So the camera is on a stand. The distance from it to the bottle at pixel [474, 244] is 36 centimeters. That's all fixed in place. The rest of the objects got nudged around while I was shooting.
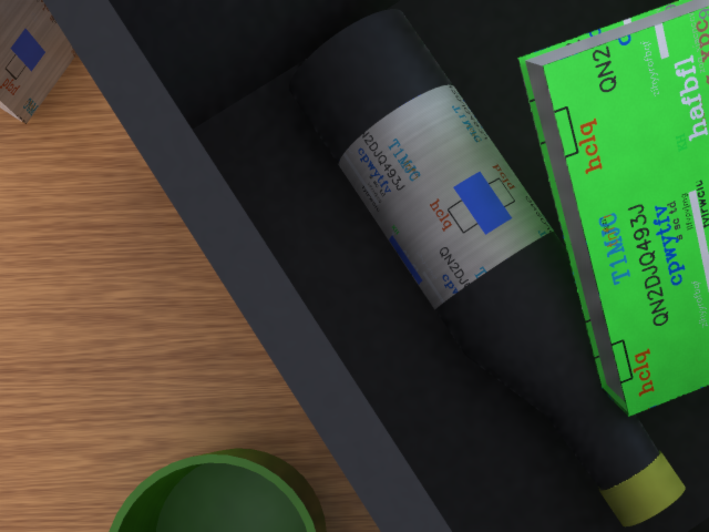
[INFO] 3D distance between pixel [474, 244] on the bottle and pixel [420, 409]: 8 centimeters
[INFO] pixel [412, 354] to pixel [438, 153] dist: 9 centimeters
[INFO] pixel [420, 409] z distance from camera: 40 centimeters
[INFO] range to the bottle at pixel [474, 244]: 36 centimeters
